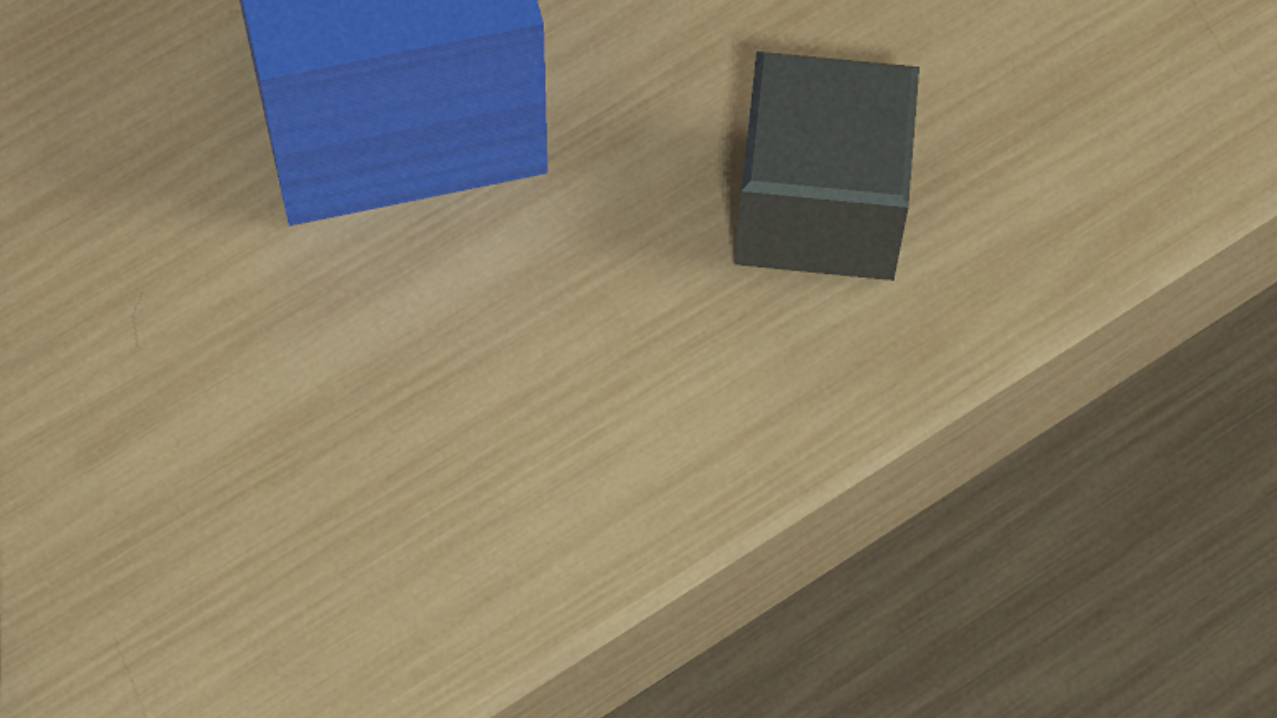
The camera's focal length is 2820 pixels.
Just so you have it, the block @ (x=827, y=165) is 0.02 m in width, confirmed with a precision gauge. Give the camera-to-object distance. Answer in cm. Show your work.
Physical span ~ 2.0 cm (as stated)
Edge pixels: (746, 157), (910, 174)
Apparent span = sqrt((910 - 746)**2 + (174 - 157)**2) = 165 px
Depth = focal length * physical span / apparent span = 2820 * 2.0 / 165 = 34.2 cm
